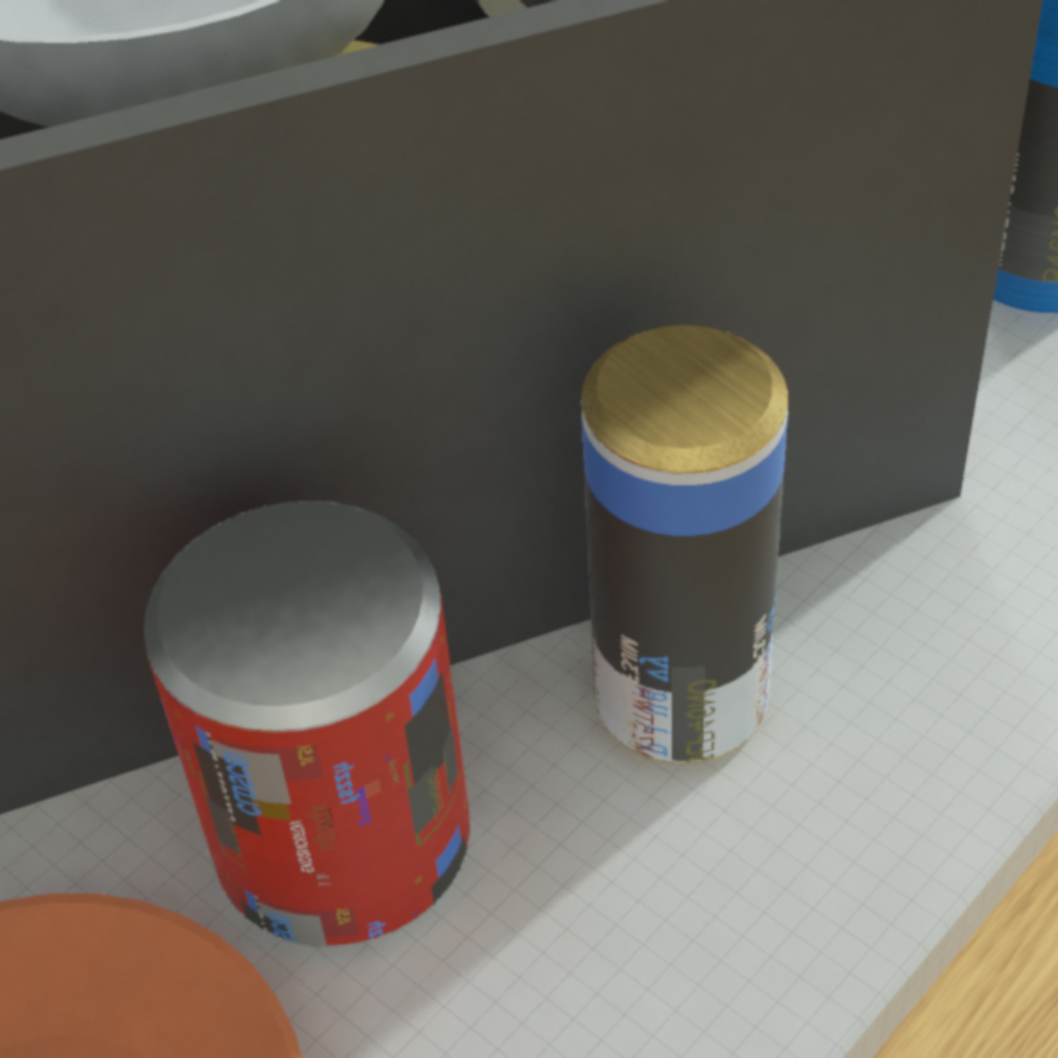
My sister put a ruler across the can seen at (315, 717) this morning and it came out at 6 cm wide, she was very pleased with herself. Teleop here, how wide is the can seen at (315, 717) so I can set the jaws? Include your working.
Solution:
Real size ≈ 6.0 cm (given)
Answer: 6.0 cm
